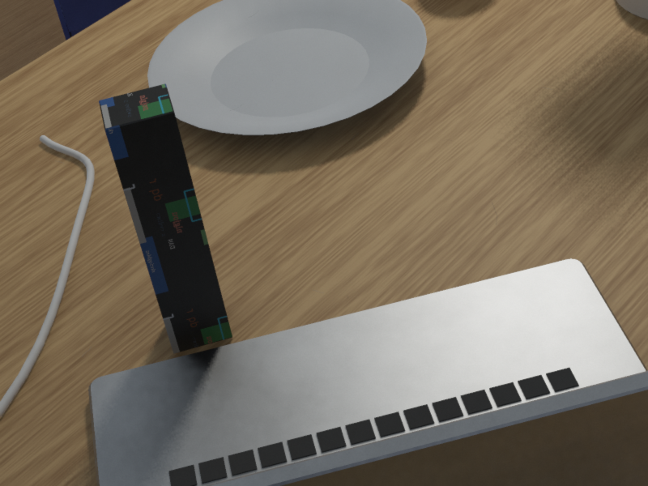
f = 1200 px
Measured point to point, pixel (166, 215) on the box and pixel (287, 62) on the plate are 37.8 cm apart.
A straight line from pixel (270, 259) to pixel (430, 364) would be 17.6 cm long.
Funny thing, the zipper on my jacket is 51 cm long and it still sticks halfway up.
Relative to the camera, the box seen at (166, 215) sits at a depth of 77 cm.
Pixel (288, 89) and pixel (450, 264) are 28 cm apart.
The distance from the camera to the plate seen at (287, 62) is 111.1 cm.
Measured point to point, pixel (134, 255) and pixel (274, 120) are 18.8 cm apart.
